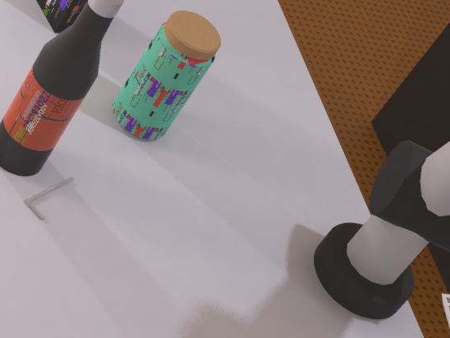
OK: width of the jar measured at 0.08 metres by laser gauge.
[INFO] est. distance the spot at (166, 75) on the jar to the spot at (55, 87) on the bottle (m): 0.22
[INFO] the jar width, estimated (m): 0.08
